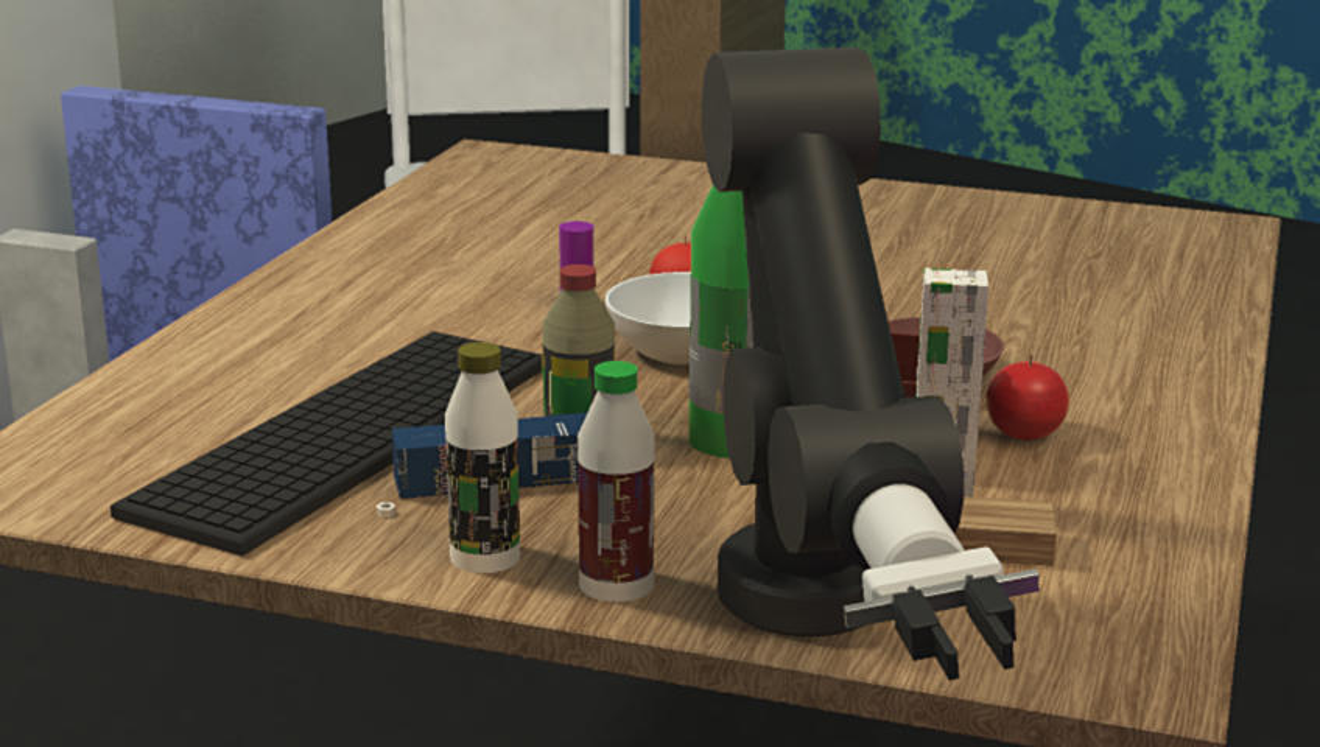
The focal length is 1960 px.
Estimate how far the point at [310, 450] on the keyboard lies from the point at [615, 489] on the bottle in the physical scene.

about 0.34 m

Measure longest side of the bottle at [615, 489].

about 0.17 m

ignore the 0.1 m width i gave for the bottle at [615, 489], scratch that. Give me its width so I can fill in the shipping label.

about 0.05 m

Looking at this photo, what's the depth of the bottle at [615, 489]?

about 1.37 m

